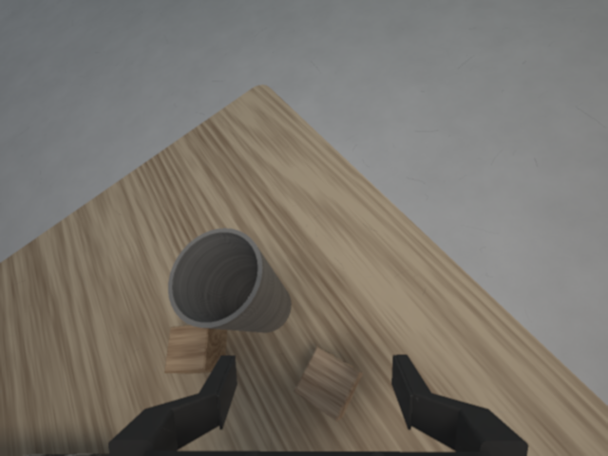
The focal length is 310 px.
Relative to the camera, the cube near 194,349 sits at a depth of 252 millimetres.
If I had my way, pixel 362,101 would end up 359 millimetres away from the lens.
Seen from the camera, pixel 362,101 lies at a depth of 371 millimetres.
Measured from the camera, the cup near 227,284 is 264 millimetres away.
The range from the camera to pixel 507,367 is 227 millimetres.
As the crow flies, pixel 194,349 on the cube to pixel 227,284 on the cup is 57 millimetres.
